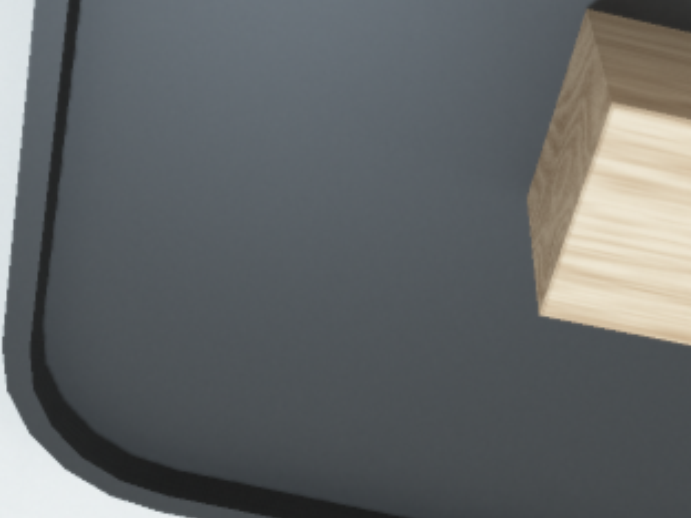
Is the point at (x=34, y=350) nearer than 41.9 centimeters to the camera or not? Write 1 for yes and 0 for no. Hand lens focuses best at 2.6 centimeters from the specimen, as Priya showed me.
1
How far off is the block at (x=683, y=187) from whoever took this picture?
20.4 centimeters
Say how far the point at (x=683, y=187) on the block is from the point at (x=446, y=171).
7 centimeters
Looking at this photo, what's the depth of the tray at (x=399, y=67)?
24.9 centimeters
